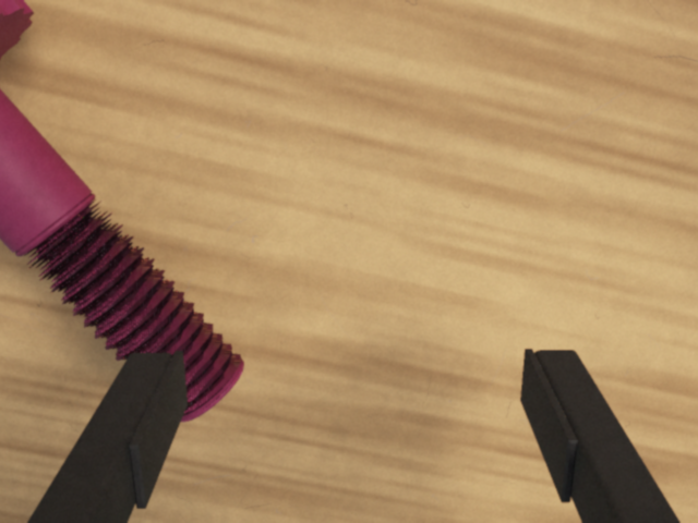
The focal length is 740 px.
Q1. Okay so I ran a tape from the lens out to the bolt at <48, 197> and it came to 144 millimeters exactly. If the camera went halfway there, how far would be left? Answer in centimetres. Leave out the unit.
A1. 7.2

